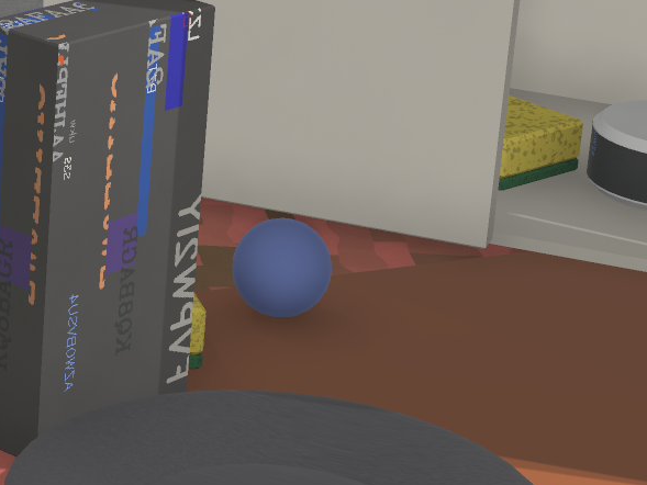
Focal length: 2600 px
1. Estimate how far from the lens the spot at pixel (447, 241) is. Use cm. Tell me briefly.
Its depth is about 122.4 cm.
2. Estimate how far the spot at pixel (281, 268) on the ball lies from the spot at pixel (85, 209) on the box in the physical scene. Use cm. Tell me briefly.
Straight line: 17 cm.
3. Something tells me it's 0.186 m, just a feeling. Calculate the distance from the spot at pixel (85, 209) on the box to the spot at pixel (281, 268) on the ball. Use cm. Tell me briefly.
They're about 17 cm apart.
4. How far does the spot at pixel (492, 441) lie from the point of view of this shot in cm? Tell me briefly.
Close to 102.3 cm.
